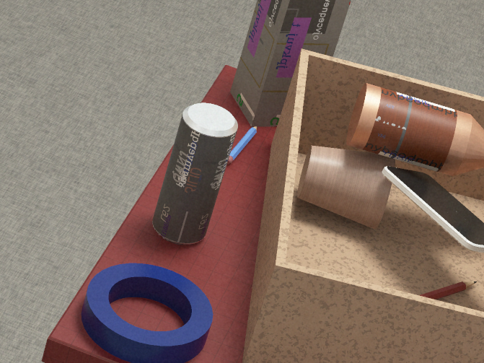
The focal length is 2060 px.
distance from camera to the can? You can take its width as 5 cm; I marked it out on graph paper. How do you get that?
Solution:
True span ≈ 5.0 cm (given)
Endpoints: (168, 166), (220, 181)
Apparent span = √((220 - 168)² + (181 - 166)²) = 54 px
Distance = focal length × true span / apparent span = 2060 × 5.0 / 54 = 190.7 cm
